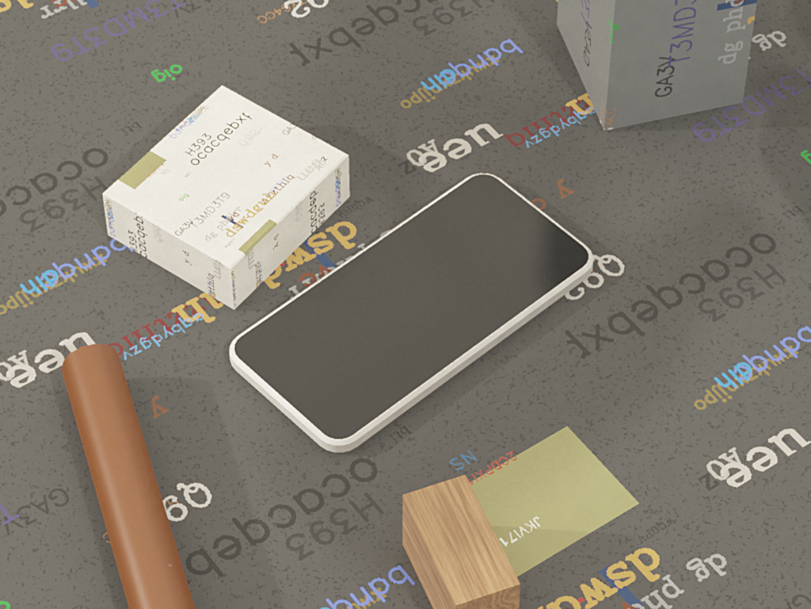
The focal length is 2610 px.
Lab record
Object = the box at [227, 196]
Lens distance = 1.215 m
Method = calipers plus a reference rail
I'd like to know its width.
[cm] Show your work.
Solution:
Depth = 121.5 cm, as given
Endpoints: (157, 263), (295, 127)
Apparent size = sqrt((295 - 157)**2 + (263 - 127)**2) = 194 px
Actual size = depth * apparent size / focal length = 121.5 * 194 / 2610 = 9.0 cm
